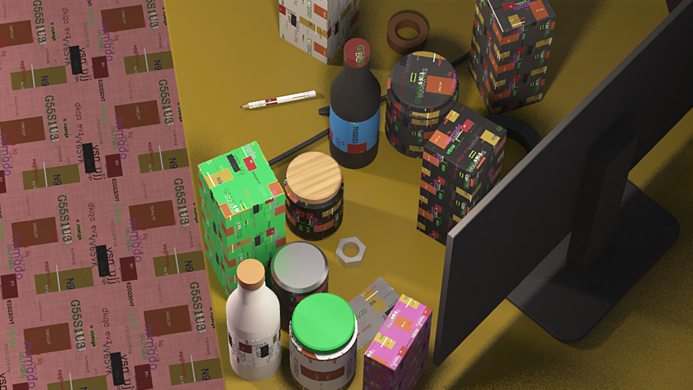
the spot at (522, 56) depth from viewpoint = 8.7 feet
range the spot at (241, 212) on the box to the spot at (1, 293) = 4.3 feet
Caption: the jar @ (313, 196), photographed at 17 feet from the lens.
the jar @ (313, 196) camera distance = 17 feet
